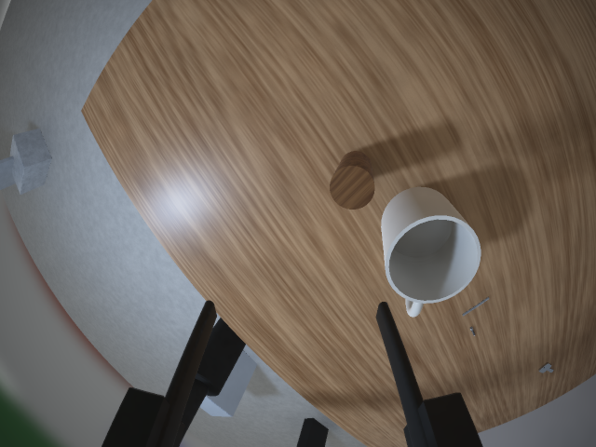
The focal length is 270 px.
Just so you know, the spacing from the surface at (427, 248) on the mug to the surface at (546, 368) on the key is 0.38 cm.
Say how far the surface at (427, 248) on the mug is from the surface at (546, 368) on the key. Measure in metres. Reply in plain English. Roughly 0.38 meters. The 0.38 cm figure must have the wrong number or unit.
